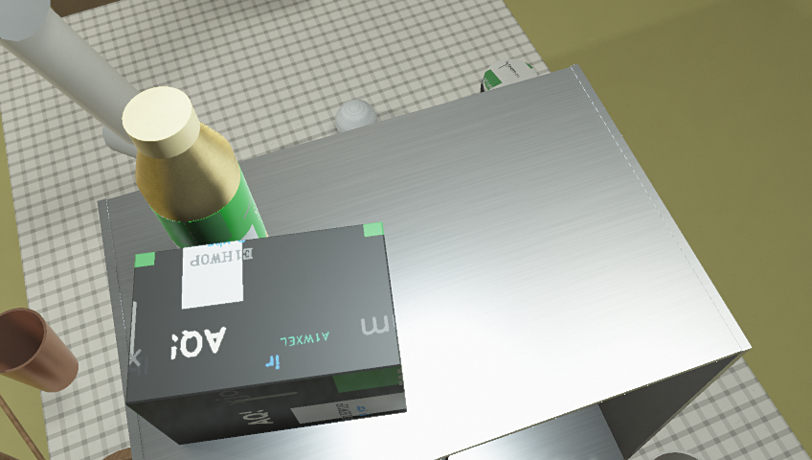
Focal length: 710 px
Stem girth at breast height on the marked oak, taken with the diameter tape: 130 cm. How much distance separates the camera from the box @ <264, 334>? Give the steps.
Actual span ≈ 11.8 cm
Edge pixels: (129, 353), (394, 318)
Apparent span = √((394 − 129)² + (353 − 318)²) = 267 px
Distance from the camera = focal length × actual span / apparent span = 710 × 11.8 / 267 = 31.4 cm
